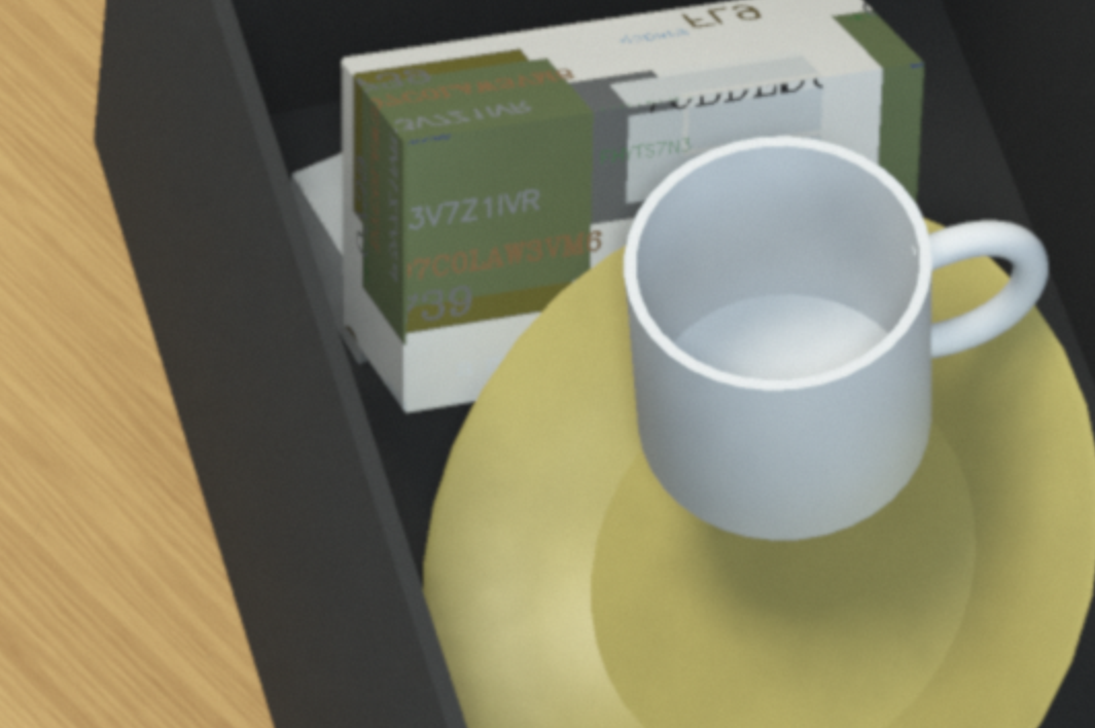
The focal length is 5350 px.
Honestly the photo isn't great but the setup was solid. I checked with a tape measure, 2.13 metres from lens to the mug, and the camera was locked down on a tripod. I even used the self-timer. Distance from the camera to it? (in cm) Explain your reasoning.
Depth ~ 213.0 cm (from the question)
There's nothing to calculate: the depth is 213.0 cm.
